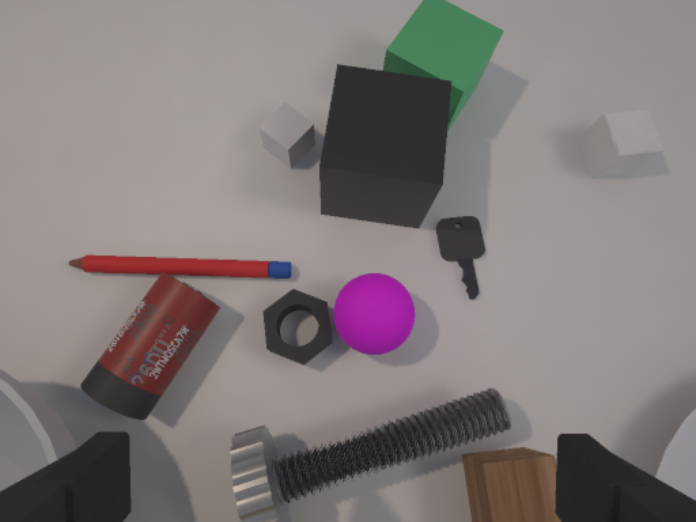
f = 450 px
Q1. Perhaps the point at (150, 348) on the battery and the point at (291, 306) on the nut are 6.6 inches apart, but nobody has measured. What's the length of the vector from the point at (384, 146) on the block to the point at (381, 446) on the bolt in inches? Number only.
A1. 5.3

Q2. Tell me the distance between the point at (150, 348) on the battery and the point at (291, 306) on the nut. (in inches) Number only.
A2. 2.6

